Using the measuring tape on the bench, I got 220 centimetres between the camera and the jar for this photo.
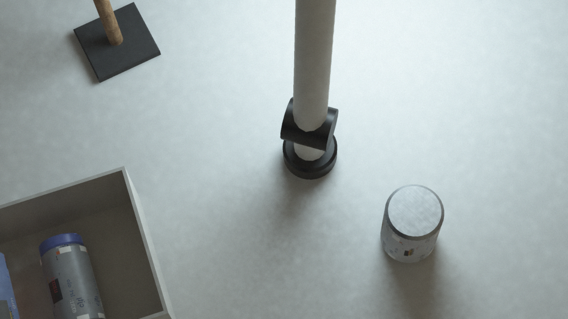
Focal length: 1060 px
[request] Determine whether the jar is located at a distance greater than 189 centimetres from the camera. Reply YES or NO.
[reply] YES
